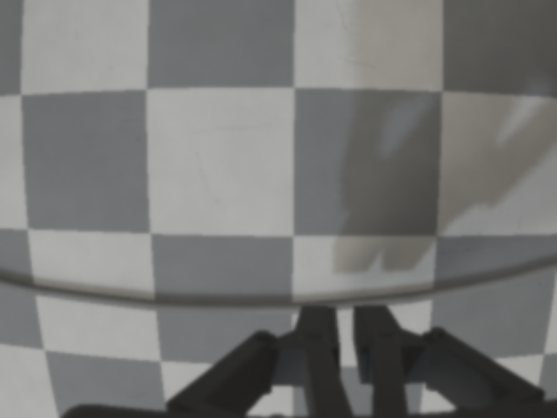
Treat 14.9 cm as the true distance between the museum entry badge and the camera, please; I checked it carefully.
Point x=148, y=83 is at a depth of 18.1 cm.
